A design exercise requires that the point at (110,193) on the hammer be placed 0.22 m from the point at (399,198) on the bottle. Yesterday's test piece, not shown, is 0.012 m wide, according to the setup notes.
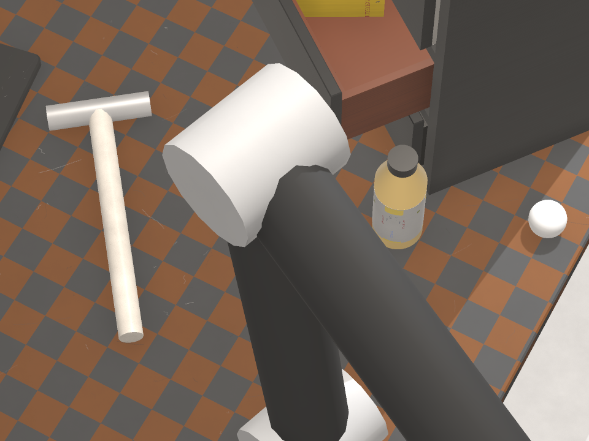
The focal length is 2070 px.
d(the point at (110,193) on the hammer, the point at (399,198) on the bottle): 0.31 m
